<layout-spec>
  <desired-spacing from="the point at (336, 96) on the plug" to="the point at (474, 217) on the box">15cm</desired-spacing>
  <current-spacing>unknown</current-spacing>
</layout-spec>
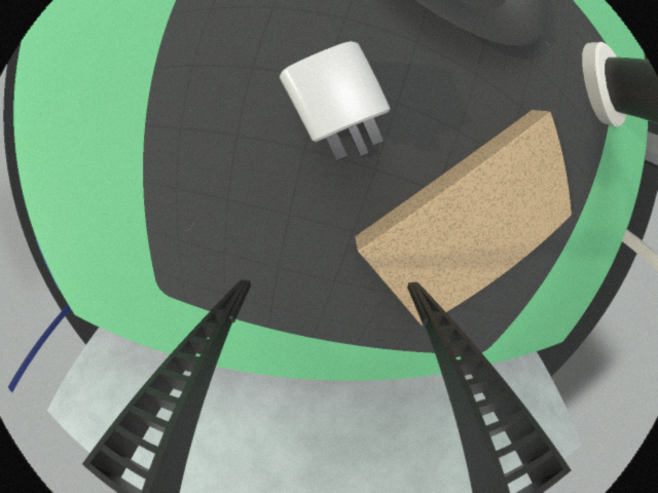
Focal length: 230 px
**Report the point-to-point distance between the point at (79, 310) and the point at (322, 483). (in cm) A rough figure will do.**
52

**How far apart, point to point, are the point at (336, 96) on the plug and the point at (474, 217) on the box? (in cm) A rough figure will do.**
11

